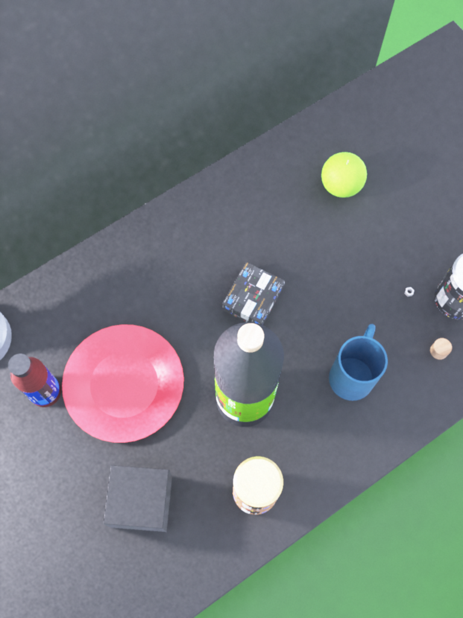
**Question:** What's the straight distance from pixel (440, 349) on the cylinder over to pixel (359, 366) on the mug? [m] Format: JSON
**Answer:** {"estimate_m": 0.129}

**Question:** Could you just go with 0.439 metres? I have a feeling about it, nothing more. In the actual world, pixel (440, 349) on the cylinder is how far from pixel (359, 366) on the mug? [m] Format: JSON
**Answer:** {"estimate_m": 0.129}

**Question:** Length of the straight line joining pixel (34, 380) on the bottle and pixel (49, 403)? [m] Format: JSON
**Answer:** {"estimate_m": 0.106}

